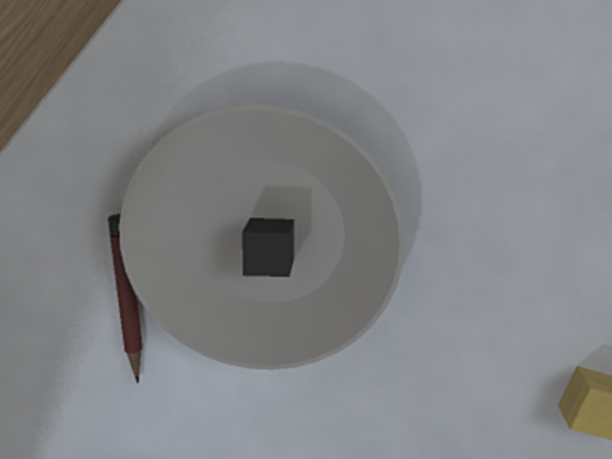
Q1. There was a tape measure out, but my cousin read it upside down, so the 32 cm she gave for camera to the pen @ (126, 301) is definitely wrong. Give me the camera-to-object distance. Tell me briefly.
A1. The range from the camera to the pen @ (126, 301) is 39.4 cm.

